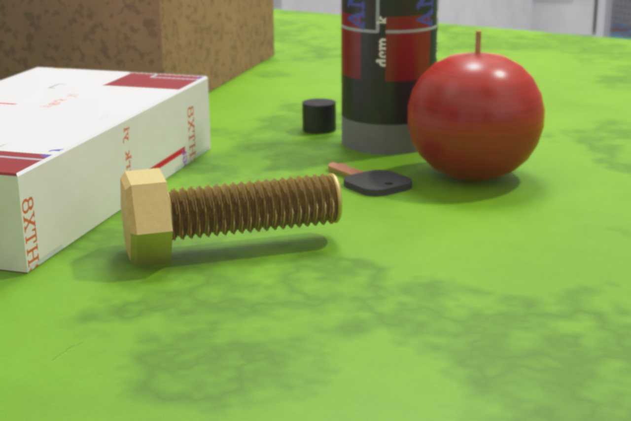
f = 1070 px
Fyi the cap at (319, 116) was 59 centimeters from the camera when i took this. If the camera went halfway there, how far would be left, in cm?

29.5

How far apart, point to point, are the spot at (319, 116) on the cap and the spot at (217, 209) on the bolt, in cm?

19

